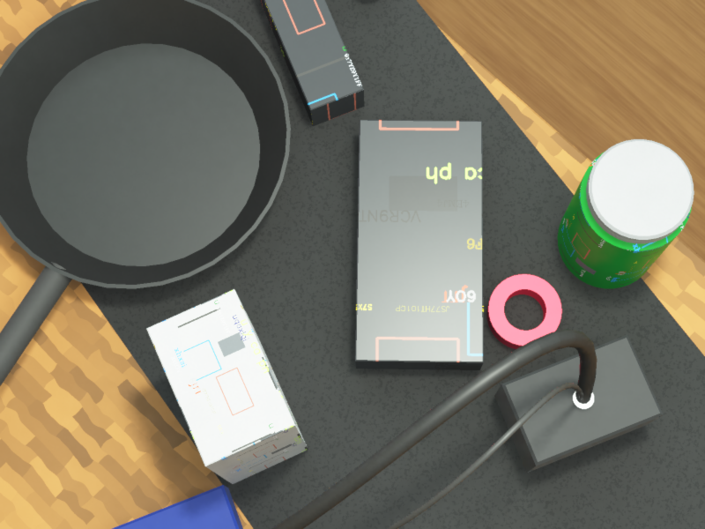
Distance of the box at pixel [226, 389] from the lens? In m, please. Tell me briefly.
Roughly 0.85 m from the viewpoint.
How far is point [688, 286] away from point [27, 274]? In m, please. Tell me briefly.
Just about 0.51 m.
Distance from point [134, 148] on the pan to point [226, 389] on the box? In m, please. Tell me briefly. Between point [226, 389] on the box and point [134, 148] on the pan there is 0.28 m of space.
From what you told me, 0.28 m.
